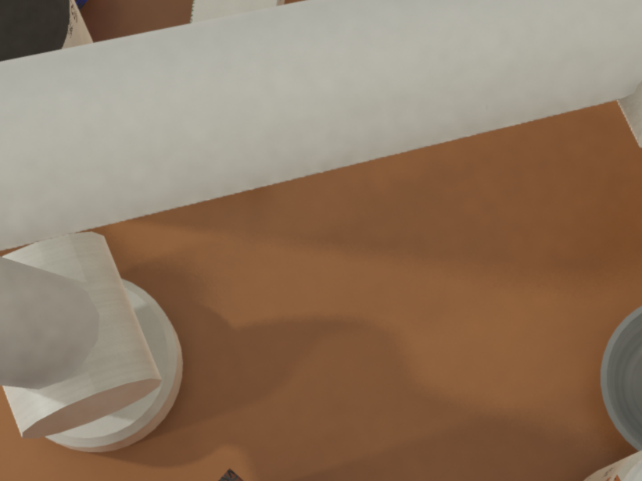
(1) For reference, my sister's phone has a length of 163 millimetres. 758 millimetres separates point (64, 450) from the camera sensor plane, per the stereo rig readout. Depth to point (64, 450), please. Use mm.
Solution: 758 millimetres
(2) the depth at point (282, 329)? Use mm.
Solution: About 770 millimetres
